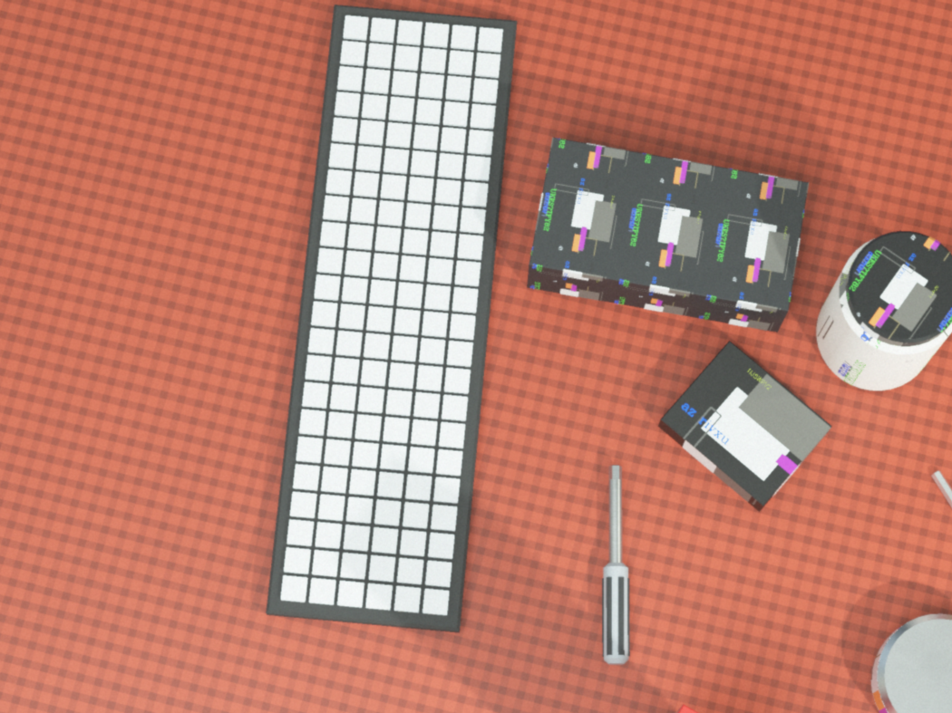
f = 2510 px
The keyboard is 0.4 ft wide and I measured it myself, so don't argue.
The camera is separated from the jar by 4.9 ft.
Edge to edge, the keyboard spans 0.4 ft.
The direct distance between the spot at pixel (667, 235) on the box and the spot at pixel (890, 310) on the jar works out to 0.5 ft.
